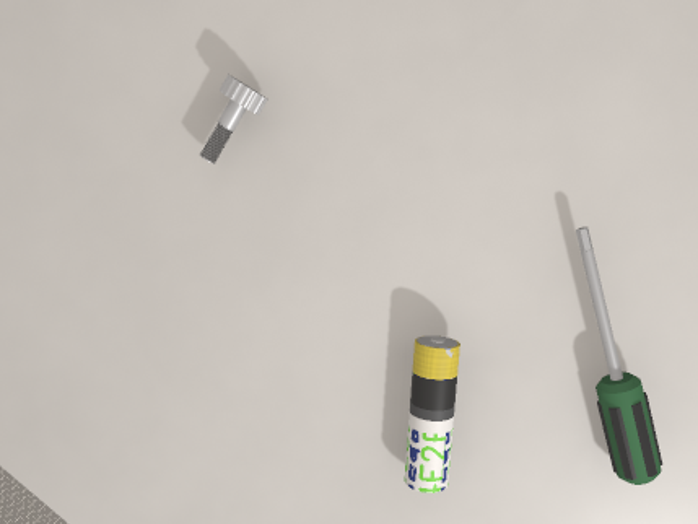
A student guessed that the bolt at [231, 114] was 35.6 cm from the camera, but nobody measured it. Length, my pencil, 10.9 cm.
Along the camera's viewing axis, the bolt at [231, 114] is 27.2 cm out.
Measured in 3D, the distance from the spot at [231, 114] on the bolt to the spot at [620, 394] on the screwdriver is 21 cm.
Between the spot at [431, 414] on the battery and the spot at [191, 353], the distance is 12 cm.
